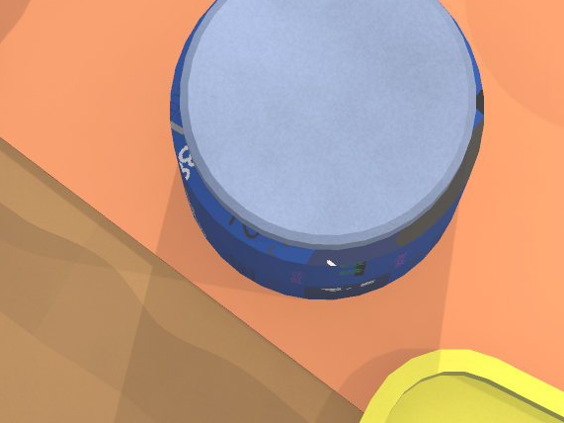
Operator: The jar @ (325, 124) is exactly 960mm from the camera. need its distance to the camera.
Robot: 960mm
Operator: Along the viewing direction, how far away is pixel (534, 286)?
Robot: ~1099mm
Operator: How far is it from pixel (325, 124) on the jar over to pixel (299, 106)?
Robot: ~10mm
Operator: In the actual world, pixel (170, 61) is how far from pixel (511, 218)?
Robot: ~134mm
